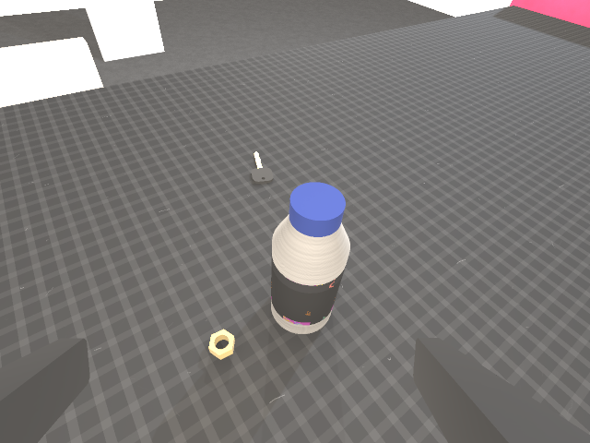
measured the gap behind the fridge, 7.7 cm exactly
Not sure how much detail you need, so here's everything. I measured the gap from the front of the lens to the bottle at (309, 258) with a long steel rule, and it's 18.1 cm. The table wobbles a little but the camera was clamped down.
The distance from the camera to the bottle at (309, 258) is 18.1 cm.
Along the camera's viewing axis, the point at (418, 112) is 48.8 cm out.
